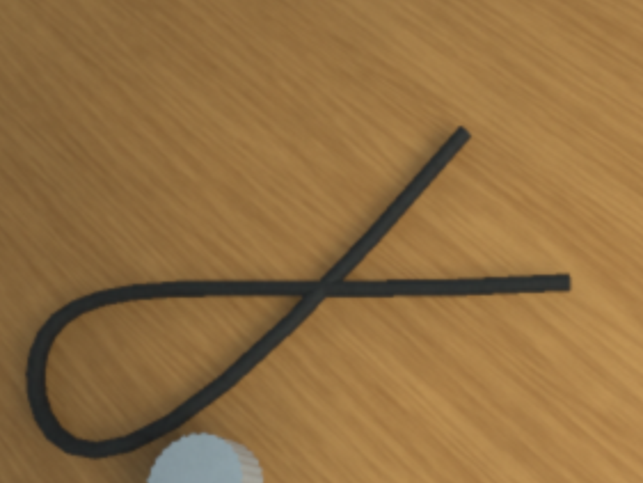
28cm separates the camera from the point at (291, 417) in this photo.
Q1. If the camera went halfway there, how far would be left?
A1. 14cm.

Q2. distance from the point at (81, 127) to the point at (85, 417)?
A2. About 16.1cm.

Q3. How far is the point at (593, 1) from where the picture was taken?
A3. About 32.8cm.

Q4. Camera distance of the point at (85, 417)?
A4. About 31cm.

